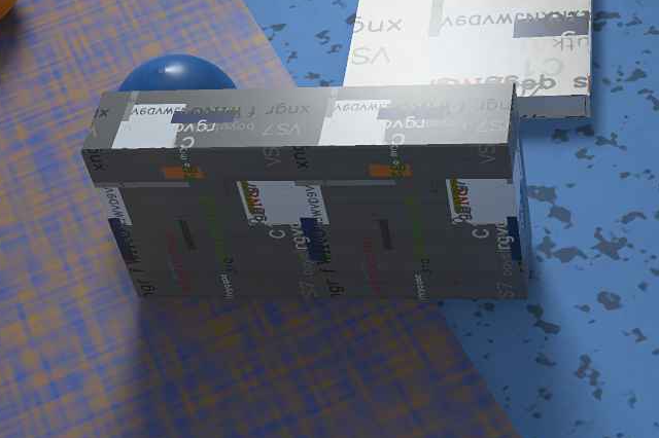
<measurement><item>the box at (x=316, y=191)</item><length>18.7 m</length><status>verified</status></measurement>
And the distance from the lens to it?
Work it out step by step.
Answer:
18.7 m can't be right, so I'll go by the picture.
Actual span ≈ 18.7 cm
Edge pixels: (96, 191), (526, 191)
Span in the image = 526 - 96 = 430 px
Focal length ≈ 1510 px
Distance from the camera = focal length · actual span / span in the image = 1510 · 18.7 / 430 = 65.7 cm
